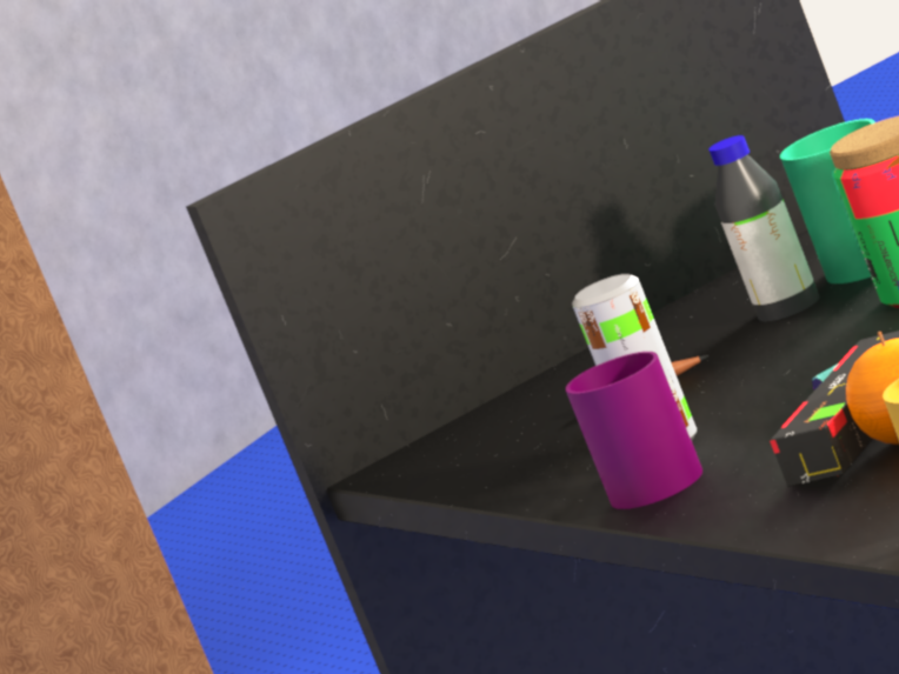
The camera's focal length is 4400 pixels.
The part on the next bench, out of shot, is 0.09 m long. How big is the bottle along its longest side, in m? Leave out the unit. 0.15
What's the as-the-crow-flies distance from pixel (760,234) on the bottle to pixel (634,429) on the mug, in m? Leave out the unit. 0.4
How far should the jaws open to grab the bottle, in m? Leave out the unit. 0.05
